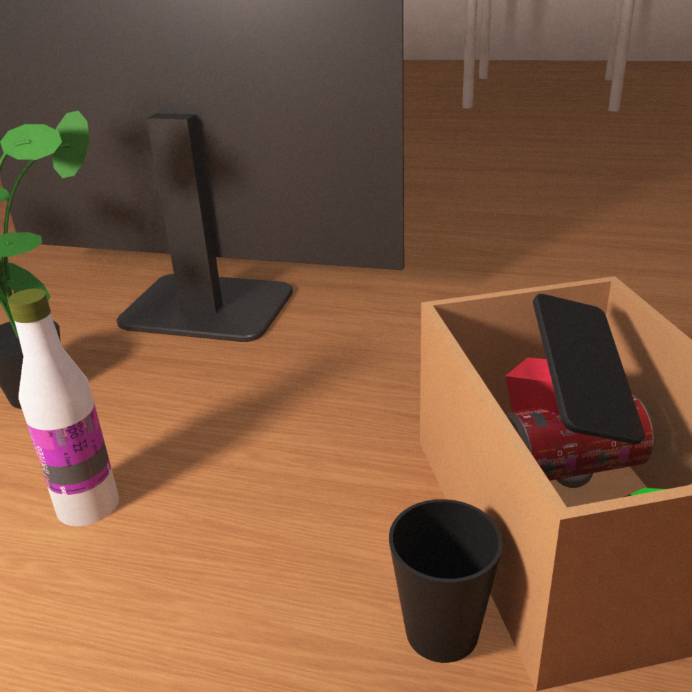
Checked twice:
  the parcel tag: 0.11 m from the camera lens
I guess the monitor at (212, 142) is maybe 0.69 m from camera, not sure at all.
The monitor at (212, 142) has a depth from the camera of 0.95 m.
